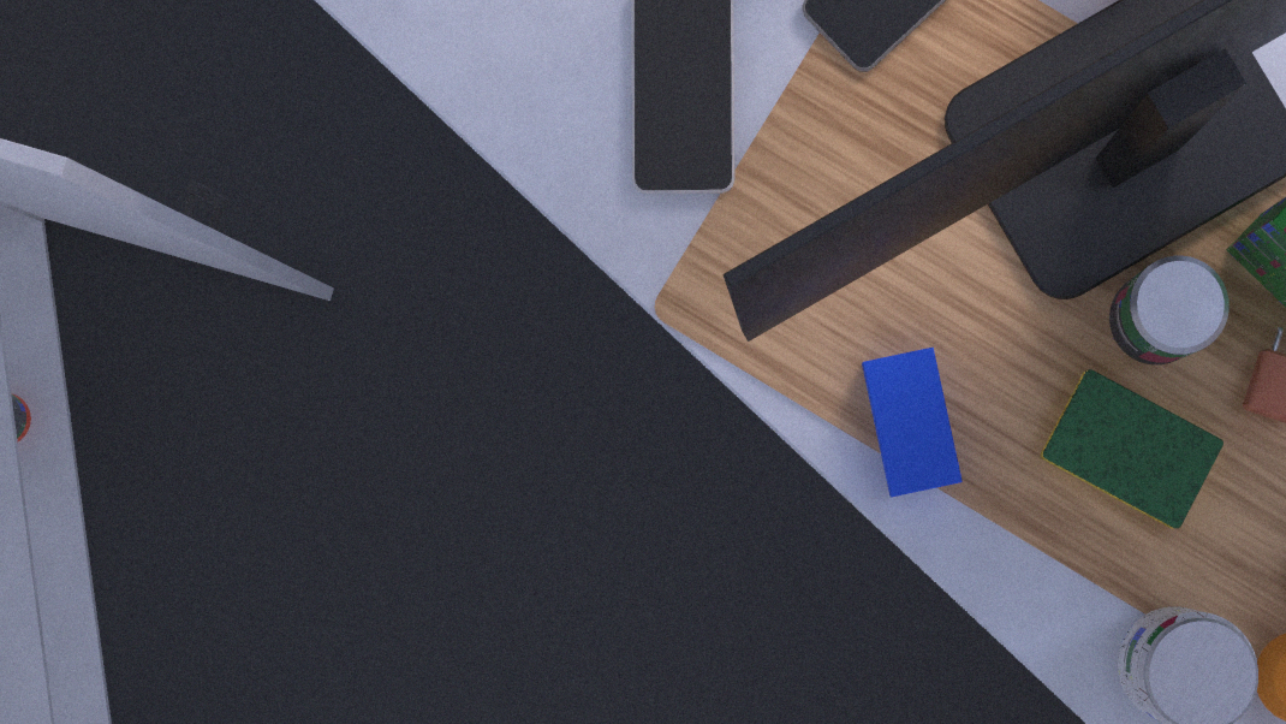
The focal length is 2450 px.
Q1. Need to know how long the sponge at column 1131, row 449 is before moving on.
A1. around 0.11 metres

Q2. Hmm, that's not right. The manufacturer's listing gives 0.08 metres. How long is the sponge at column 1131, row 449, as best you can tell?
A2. 0.08 metres

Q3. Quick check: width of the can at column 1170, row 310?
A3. around 0.05 metres

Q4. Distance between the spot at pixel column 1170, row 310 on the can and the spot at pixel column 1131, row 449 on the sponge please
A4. around 0.1 metres

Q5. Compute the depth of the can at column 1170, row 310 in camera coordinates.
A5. around 1.2 metres

